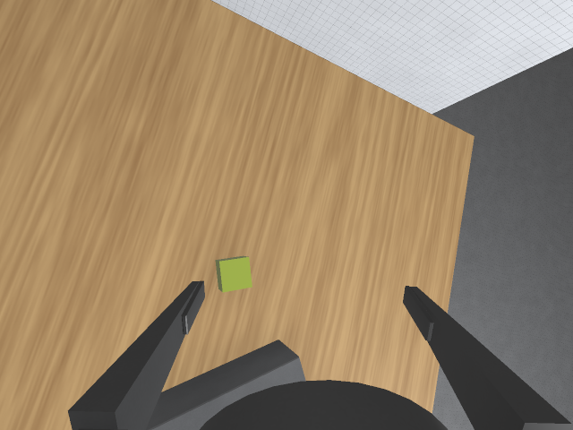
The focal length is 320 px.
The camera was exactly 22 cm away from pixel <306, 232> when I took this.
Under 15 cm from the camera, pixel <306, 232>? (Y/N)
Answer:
N
